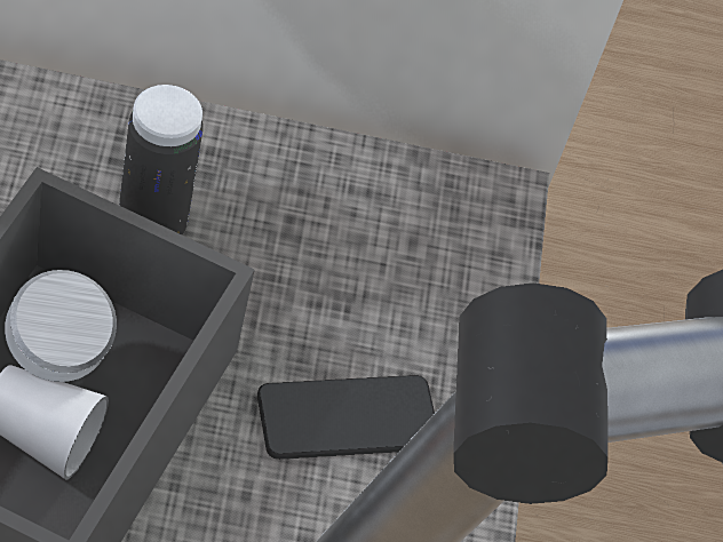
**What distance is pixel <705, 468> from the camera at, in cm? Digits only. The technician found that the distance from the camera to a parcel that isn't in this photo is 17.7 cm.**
262

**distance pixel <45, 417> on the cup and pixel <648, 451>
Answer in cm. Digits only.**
124

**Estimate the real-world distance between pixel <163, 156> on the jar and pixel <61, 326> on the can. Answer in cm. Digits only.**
18

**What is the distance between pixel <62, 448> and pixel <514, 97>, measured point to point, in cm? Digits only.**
56

